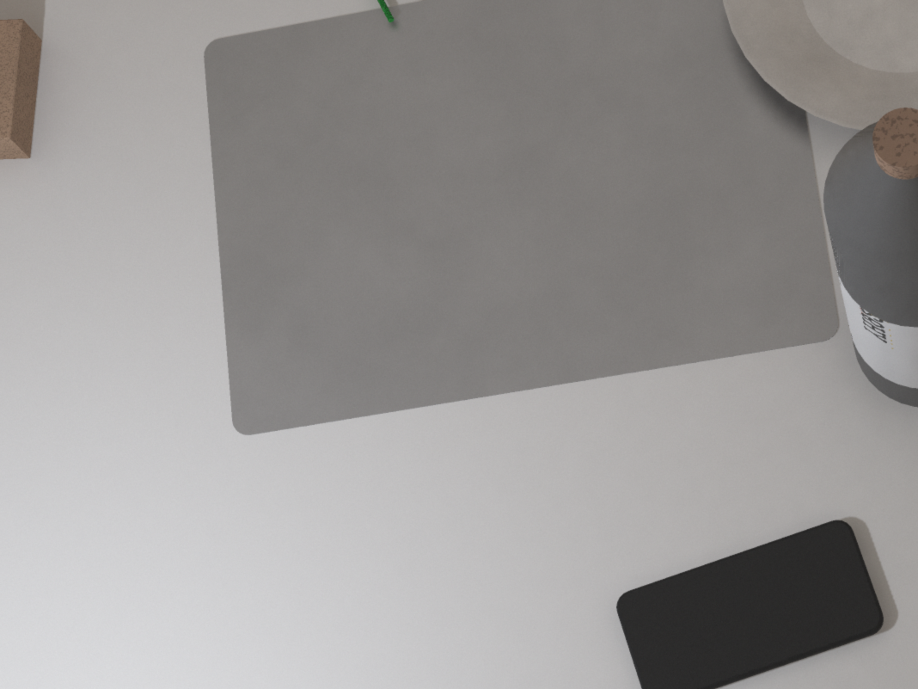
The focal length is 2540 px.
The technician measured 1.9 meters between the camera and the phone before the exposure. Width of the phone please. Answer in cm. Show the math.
Distance from the camera = 190.0 cm, as given
Edges: (729, 556), (768, 669)
Size in pixels = sqrt((768 - 729)**2 + (669 - 556)**2) = 120 px
Real size = distance from the camera * size in pixels / focal length = 190.0 * 120 / 2540 = 9.0 cm
